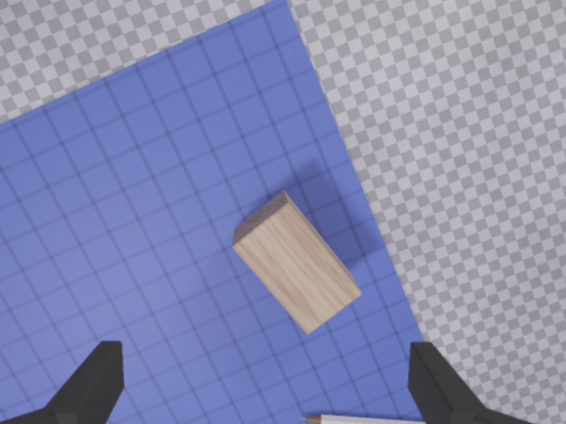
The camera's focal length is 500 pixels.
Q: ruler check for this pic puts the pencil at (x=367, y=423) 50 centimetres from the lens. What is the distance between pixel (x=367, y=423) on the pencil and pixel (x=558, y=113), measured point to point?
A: The segment joining pixel (x=367, y=423) on the pencil and pixel (x=558, y=113) has a length of 34.5 centimetres.
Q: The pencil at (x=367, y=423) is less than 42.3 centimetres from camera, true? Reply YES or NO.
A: NO.
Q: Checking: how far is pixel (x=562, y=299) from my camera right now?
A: Pixel (x=562, y=299) has a depth from the camera of 49.9 centimetres.
